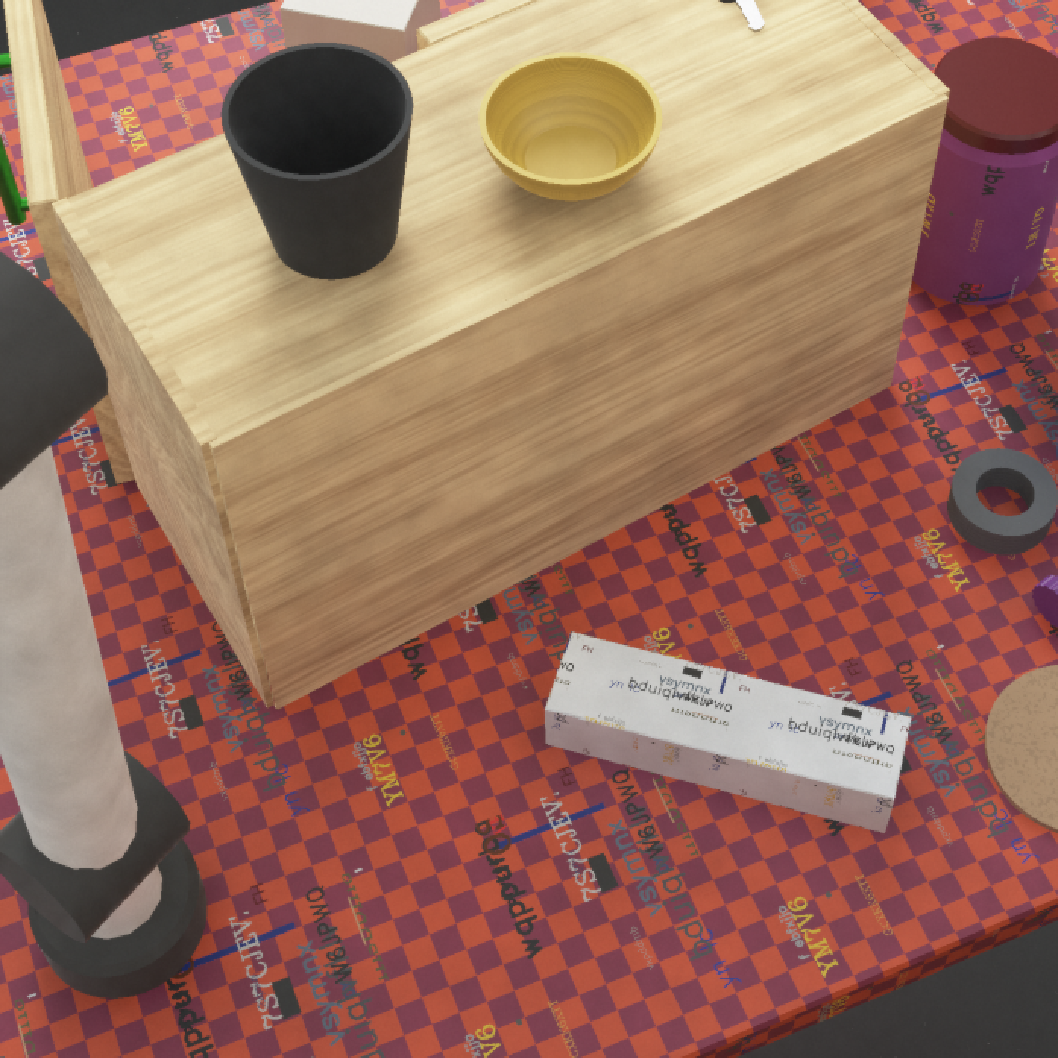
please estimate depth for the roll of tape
1.099 m
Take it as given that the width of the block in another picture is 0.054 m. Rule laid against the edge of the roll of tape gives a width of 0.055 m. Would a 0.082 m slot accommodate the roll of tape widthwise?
yes
